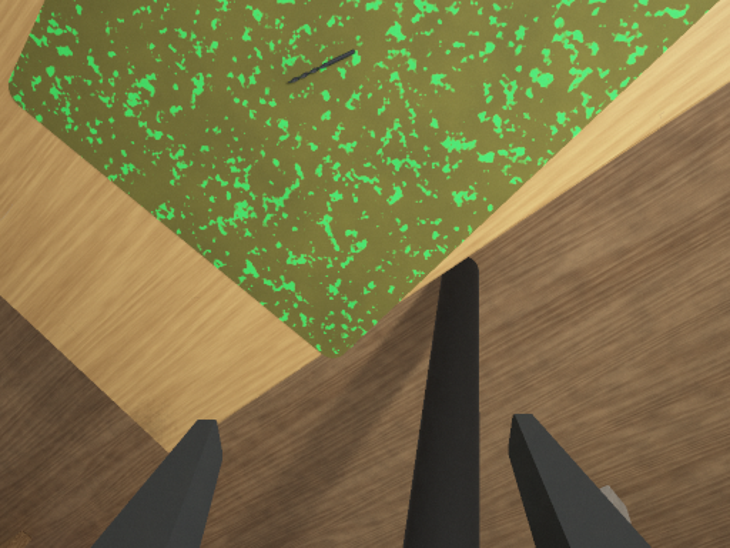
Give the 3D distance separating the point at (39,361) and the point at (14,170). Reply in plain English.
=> About 155 centimetres.
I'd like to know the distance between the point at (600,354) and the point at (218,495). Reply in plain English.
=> I'd say 131.6 centimetres.
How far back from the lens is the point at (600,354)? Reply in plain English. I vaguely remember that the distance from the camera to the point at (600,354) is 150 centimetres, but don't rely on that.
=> Estimated at 139.1 centimetres.
